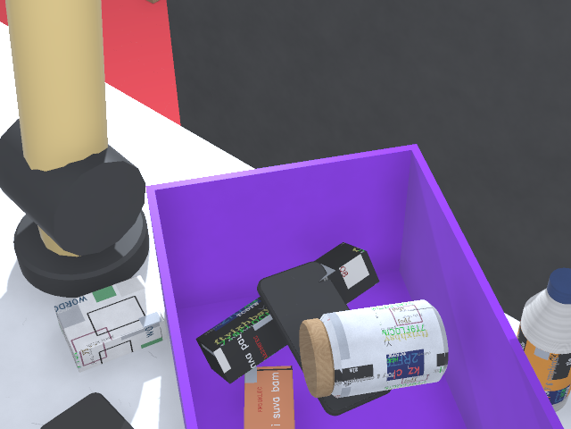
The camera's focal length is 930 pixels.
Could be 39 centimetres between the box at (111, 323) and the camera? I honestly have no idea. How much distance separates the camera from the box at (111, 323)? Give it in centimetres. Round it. 91 centimetres
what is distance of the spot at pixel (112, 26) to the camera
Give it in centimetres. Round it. 266 centimetres
